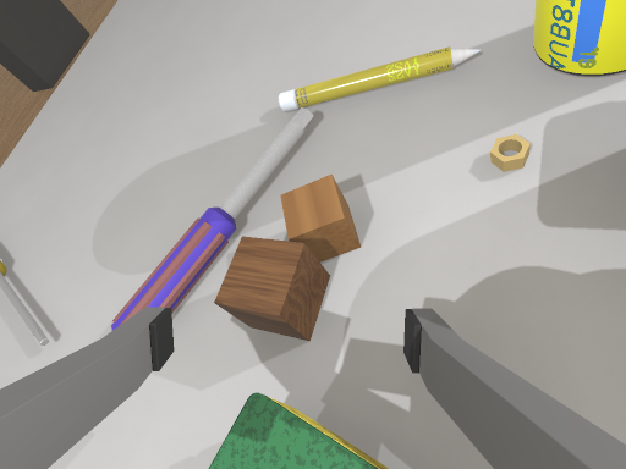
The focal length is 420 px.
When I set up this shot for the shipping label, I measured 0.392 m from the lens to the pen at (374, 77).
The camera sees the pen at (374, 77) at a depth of 0.392 m.
